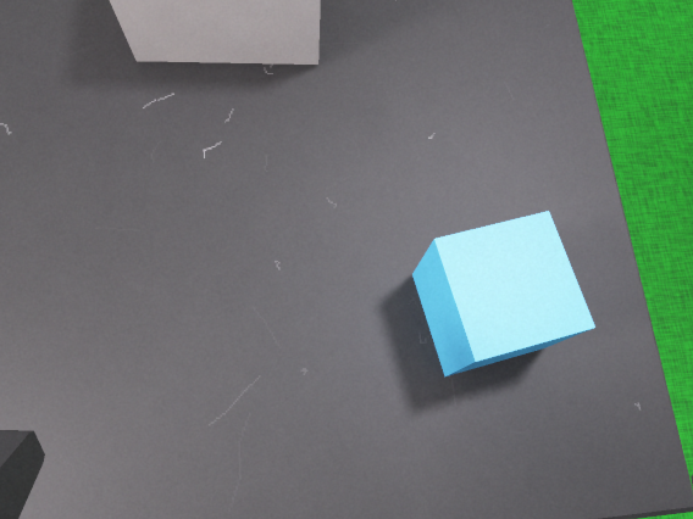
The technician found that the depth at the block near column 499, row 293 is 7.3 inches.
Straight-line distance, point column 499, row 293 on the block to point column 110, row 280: 5.6 inches.
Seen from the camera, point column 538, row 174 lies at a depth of 9.7 inches.
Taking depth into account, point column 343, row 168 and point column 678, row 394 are 45.1 inches apart.
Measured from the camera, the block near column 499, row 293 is 7.3 inches away.
